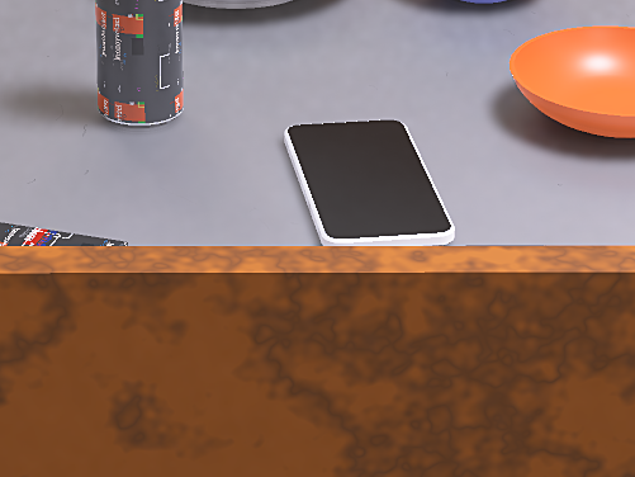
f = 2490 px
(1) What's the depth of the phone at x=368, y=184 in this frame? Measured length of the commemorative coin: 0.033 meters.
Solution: About 1.473 meters from the camera.
